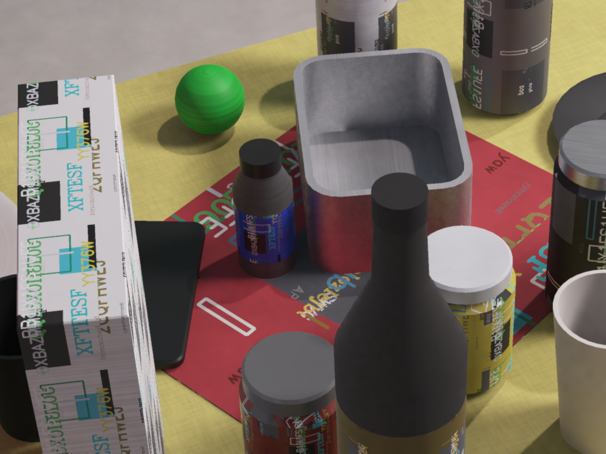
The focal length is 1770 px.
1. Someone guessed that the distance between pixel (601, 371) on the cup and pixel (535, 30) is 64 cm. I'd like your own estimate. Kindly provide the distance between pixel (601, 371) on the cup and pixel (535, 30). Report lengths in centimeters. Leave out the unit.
37.4
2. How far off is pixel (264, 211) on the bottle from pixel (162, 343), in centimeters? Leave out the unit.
11.9
